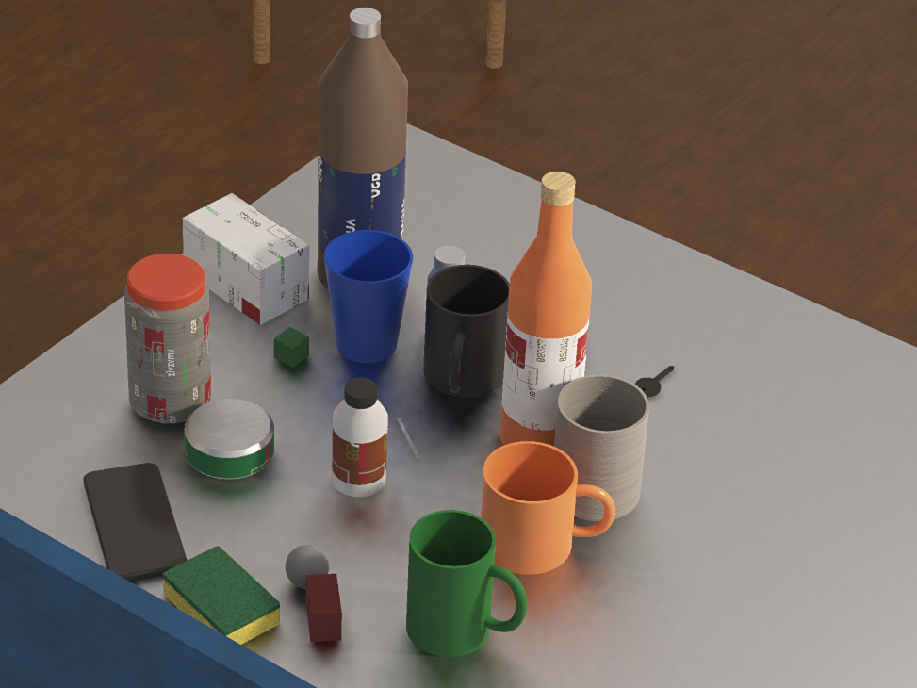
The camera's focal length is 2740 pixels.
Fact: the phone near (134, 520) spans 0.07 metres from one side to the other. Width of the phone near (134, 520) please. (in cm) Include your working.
Actual span = 7.0 cm (given)
No estimate is needed, so the answer is 7.0 cm.
